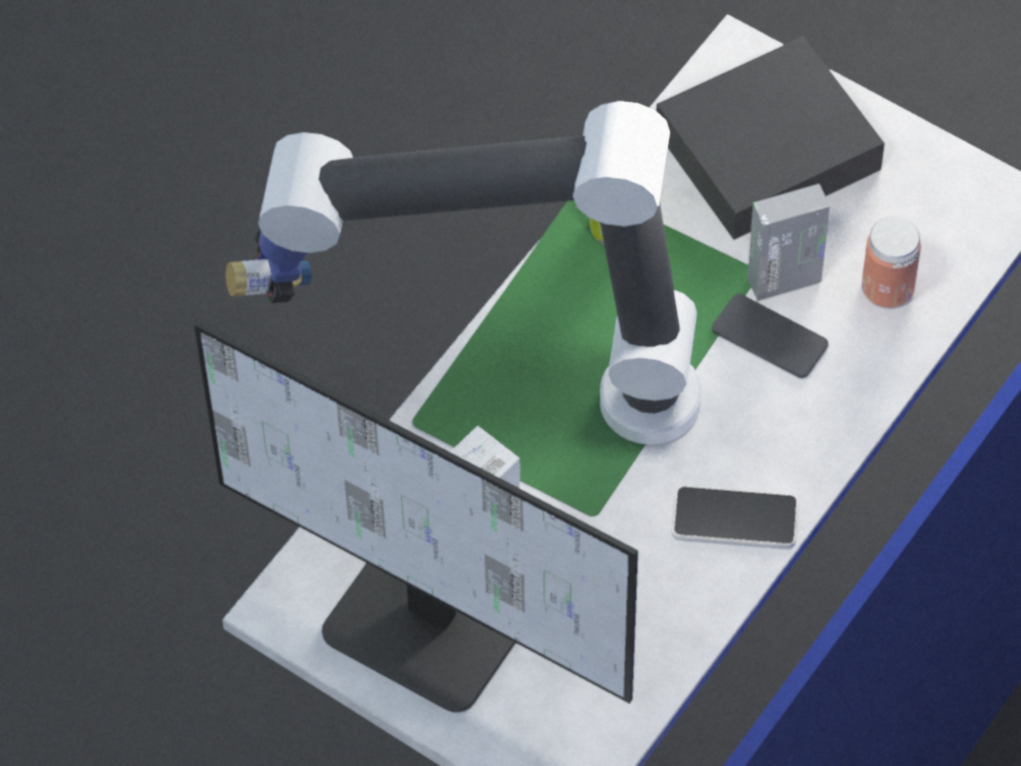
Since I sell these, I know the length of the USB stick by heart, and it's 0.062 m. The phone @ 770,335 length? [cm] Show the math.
Depth ≈ 470.8 cm
Edge pixels: (722, 310), (818, 360)
Size in pixels = √((818 - 722)² + (360 - 310)²) = 108 px
Focal length ≈ 3600 px
Physical size = depth · size in pixels / focal length = 470.8 · 108 / 3600 = 14.1 cm
